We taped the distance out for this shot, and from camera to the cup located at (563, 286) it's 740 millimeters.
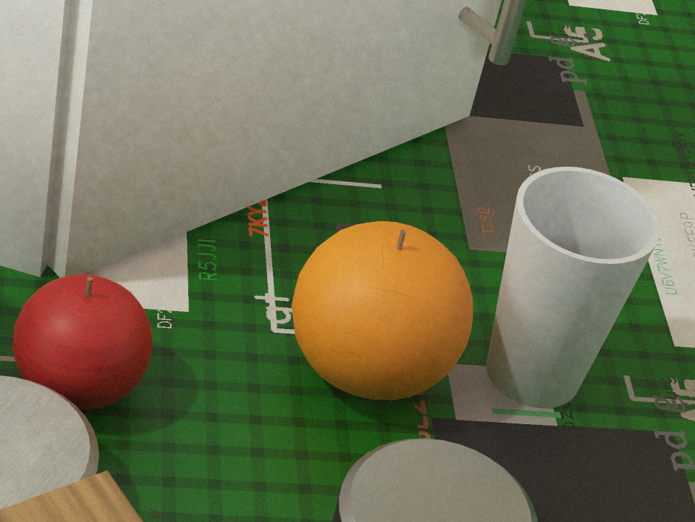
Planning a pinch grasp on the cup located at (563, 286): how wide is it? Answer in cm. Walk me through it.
Distance from the camera ≈ 74.0 cm (given)
Edges: (505, 257), (617, 317)
Apparent span = √((617 - 505)² + (317 - 257)²) = 127 px
Focal length ≈ 1780 px
True span = distance from the camera × apparent span / focal length = 74.0 × 127 / 1780 = 5.3 cm
